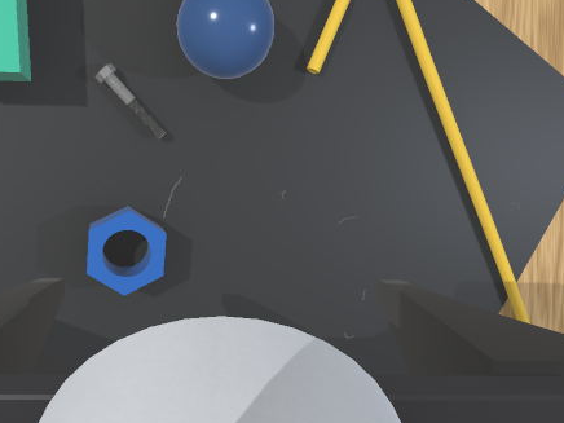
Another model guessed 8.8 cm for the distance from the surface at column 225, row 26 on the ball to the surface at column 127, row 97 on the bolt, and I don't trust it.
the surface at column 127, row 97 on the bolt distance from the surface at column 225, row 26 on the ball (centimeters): 5.4
